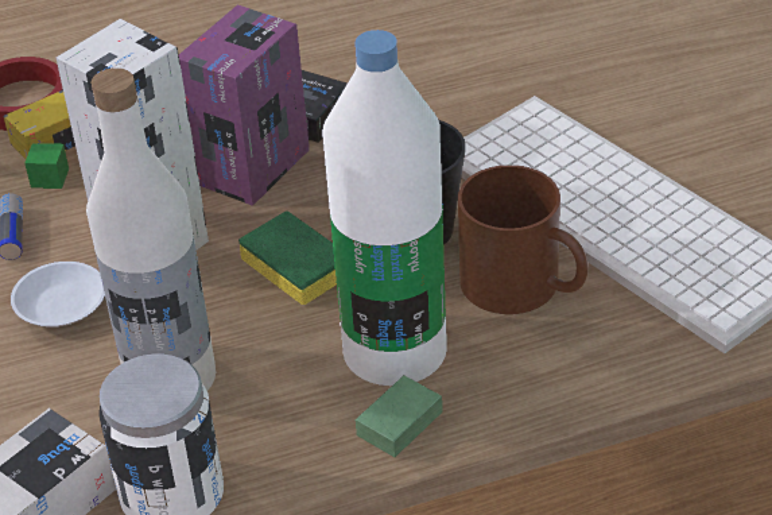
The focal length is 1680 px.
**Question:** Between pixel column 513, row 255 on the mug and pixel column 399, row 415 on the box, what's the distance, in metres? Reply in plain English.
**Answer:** A string stretched from pixel column 513, row 255 on the mug to pixel column 399, row 415 on the box would measure 0.17 metres.

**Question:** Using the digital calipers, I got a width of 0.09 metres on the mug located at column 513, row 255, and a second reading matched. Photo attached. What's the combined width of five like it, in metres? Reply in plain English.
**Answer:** That comes to 0.45 metres.

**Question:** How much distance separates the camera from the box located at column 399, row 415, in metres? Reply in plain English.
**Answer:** The box located at column 399, row 415 is at a depth of 1.27 metres.

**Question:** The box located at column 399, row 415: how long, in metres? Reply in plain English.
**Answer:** The overall length of the box located at column 399, row 415 works out to 0.06 metres.

